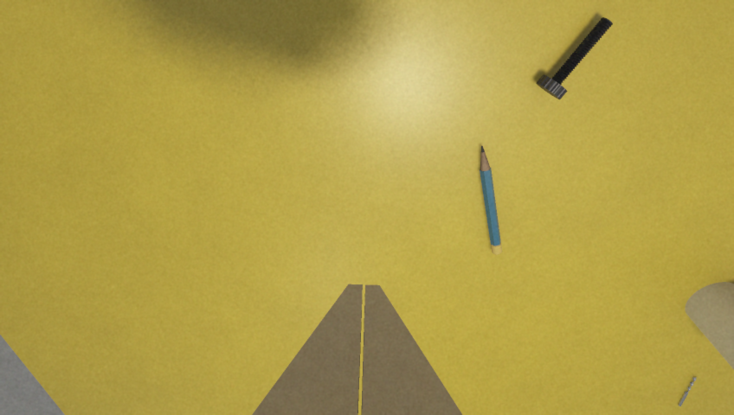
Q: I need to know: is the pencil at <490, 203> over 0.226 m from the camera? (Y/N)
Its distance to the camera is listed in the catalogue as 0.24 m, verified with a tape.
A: Y
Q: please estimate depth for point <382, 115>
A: 0.218 m
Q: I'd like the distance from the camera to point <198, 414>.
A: 0.364 m
